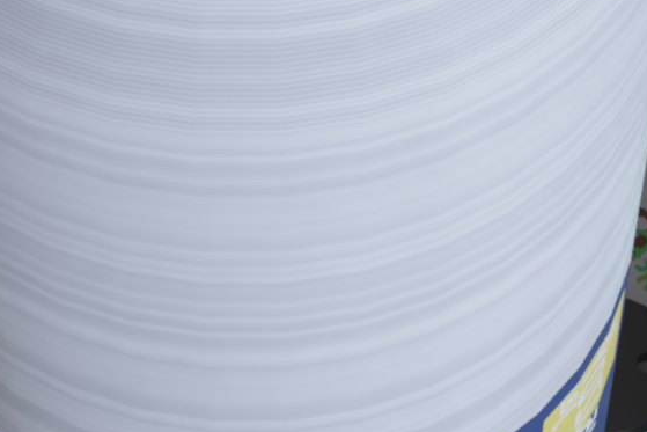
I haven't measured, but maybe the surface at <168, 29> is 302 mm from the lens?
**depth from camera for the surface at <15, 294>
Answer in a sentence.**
The surface at <15, 294> sits about 314 mm away.

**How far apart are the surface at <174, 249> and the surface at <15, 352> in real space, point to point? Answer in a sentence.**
The distance is about 38 mm.

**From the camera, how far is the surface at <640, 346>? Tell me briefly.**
Approximately 527 mm.

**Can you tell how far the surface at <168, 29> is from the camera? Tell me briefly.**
271 mm from the camera.

